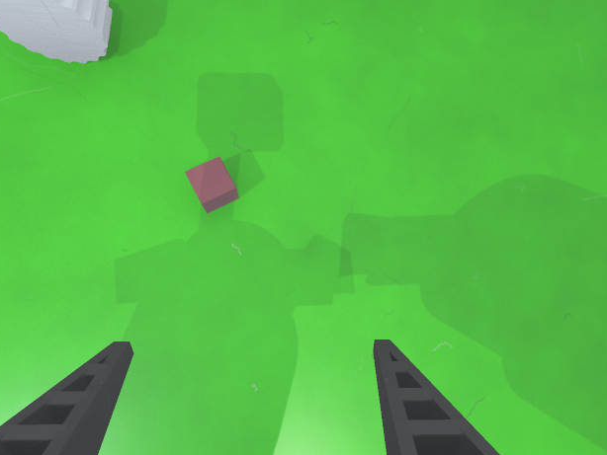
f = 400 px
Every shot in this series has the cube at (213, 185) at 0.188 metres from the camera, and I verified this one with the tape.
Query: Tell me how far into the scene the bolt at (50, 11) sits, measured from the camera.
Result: 0.178 metres
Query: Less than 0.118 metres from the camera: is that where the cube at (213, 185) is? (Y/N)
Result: N
